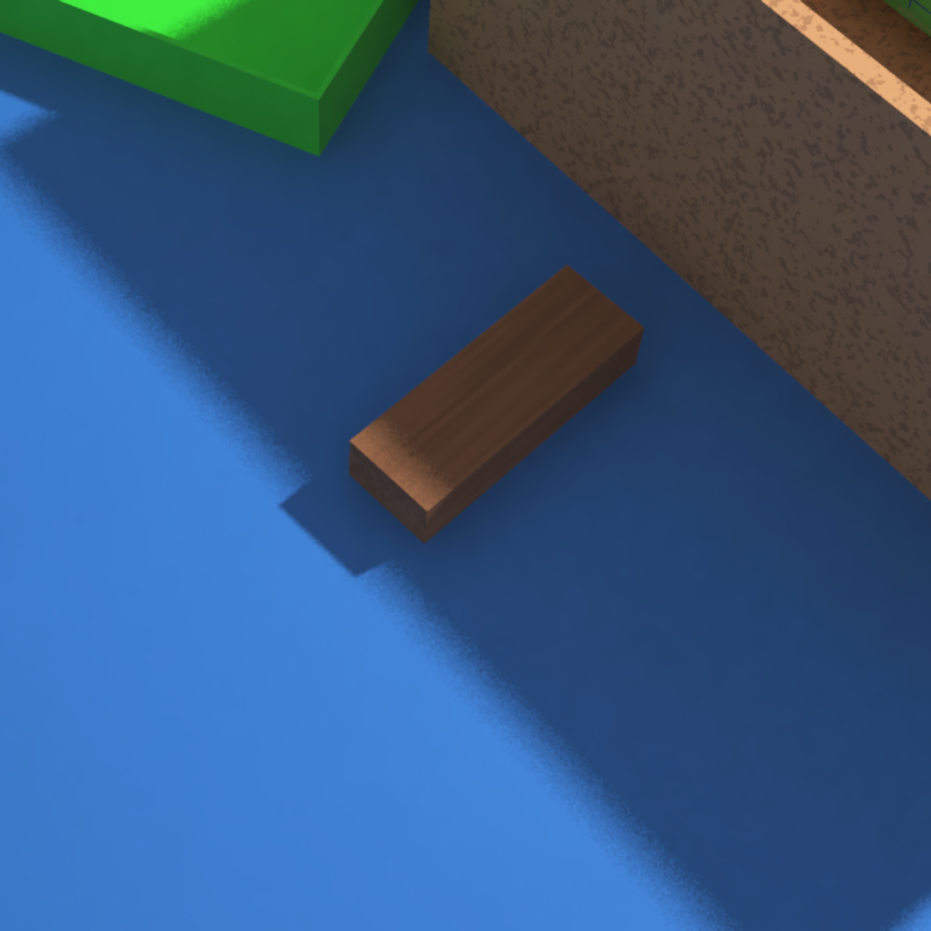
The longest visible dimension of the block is 9.1 cm.
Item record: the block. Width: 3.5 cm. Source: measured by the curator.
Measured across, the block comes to 3.5 cm.
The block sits 53.1 cm from the camera.
